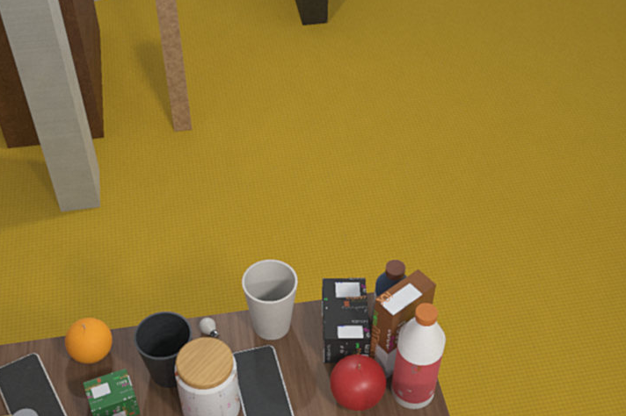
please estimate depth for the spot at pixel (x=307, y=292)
2.63 m
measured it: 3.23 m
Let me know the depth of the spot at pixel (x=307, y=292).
3.23 m
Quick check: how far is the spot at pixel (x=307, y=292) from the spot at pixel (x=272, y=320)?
1.59 m
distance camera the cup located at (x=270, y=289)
1.71 m
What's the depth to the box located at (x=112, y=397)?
1.54 m
